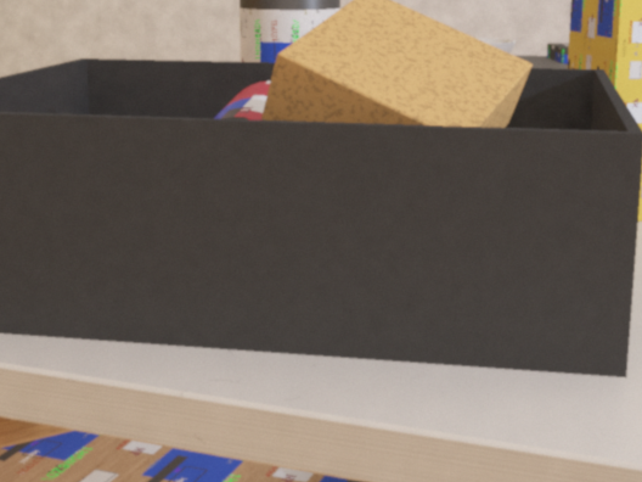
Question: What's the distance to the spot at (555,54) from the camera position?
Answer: 204.1 centimeters

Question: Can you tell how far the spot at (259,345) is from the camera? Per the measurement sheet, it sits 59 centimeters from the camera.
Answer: 59 centimeters

